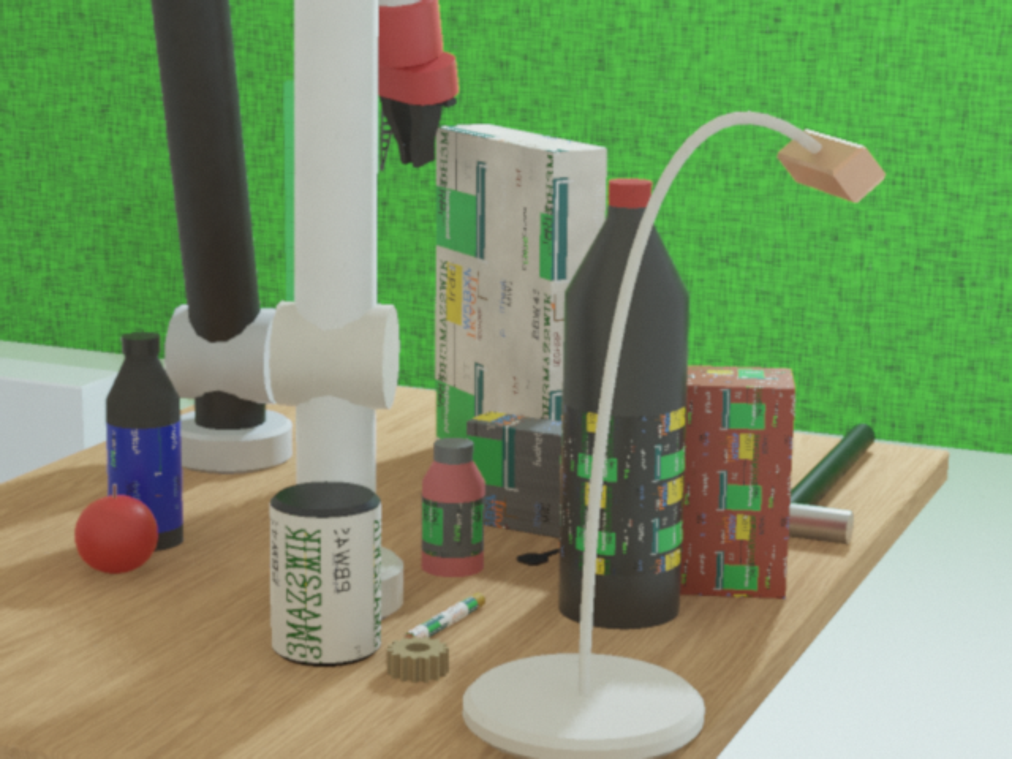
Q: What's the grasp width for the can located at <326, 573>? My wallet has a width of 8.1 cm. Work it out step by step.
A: Depth ≈ 136.9 cm
Opposite edges: (271, 573), (380, 573)
Size in the image = 380 − 271 = 109 px
Focal length ≈ 2050 px
True size = depth × size in the image / focal length = 136.9 × 109 / 2050 = 7.3 cm
